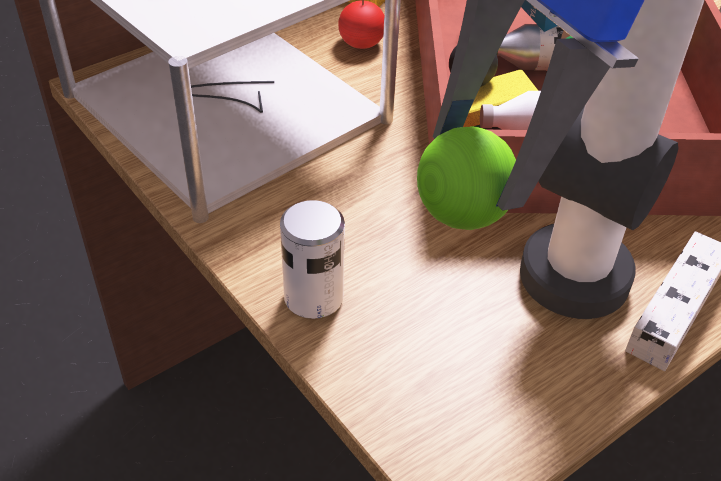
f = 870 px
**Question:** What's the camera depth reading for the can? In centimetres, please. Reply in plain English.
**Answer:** 88 centimetres from the camera.

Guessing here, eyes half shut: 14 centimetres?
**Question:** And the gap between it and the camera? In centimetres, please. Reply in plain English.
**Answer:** Approximately 88 centimetres.

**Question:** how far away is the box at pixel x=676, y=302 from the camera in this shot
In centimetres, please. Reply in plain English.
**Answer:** Estimated at 92.6 centimetres.

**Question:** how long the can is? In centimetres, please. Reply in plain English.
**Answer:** Probably 13.1 centimetres.

